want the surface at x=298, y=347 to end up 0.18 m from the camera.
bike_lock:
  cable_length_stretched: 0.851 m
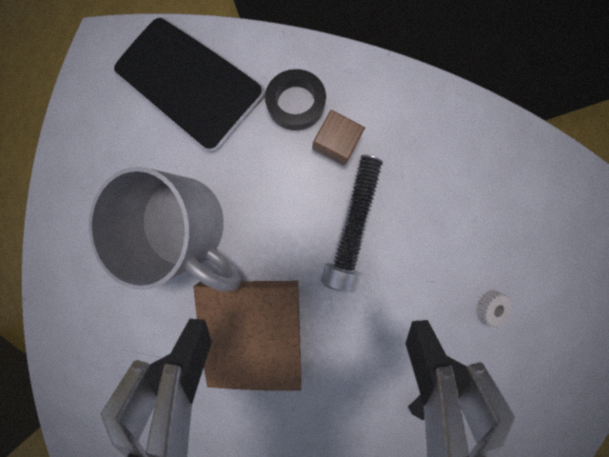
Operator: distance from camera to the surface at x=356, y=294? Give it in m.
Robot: Maybe 0.263 m.
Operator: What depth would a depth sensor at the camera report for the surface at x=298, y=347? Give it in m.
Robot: 0.245 m or so.
